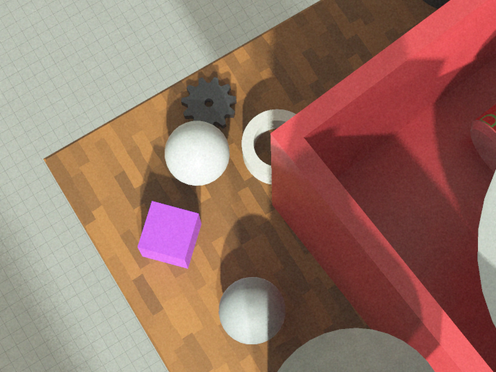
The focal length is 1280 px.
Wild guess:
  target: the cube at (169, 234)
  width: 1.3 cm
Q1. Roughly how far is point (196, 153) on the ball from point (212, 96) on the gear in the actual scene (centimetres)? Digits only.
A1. 6.1

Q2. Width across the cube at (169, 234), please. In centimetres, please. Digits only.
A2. 3.4

